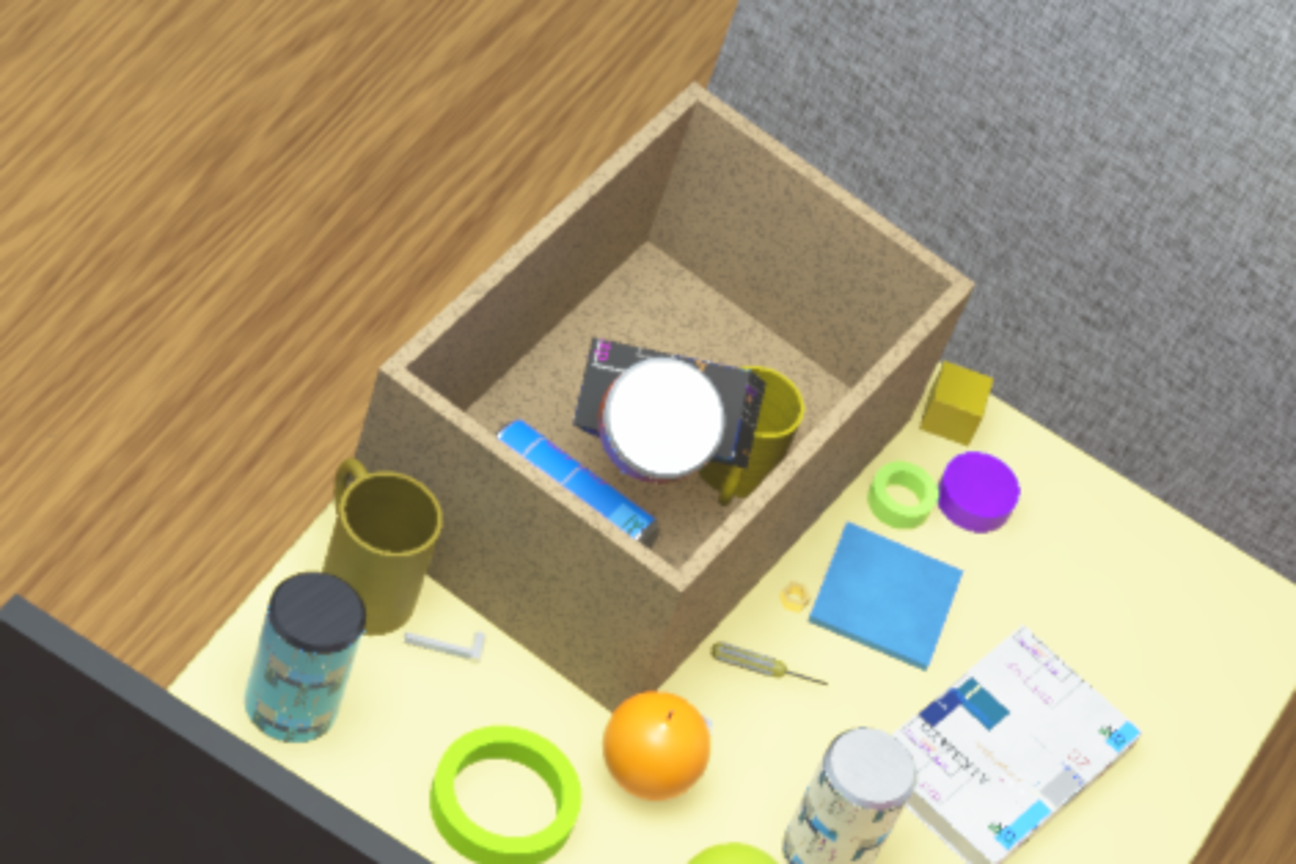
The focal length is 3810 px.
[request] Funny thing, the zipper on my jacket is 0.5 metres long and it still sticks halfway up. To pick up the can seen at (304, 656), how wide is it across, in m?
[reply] 0.06 metres
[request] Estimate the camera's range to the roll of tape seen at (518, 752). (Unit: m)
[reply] 2.64 metres
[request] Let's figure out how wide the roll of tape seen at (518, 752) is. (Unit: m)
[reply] 0.1 metres
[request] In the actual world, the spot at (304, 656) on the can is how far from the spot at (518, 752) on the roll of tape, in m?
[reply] 0.19 metres
